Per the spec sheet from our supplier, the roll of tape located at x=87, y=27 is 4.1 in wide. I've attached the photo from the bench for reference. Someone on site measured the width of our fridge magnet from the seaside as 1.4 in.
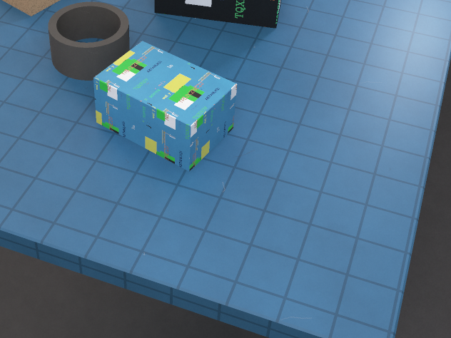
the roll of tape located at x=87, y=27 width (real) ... 4.1 in
